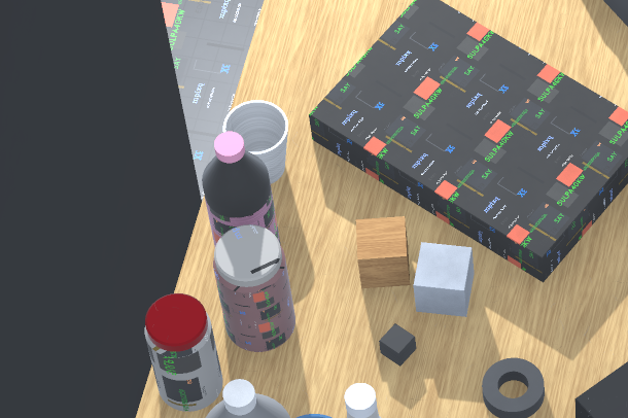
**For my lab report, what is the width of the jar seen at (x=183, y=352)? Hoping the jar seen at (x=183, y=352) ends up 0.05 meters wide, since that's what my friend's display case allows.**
The width of the jar seen at (x=183, y=352) is 0.07 meters.

